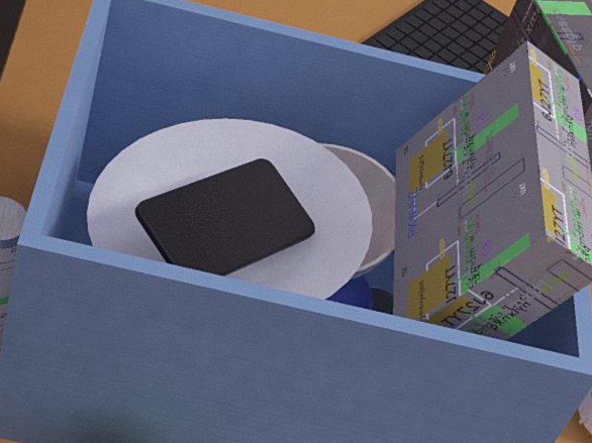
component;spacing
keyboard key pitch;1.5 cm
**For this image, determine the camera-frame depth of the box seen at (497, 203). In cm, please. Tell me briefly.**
Estimated at 96.1 cm.

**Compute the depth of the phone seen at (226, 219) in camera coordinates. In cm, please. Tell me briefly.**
It's about 100.1 cm away.

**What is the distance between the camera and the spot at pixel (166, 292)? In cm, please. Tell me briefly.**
Looks like 90.7 cm.

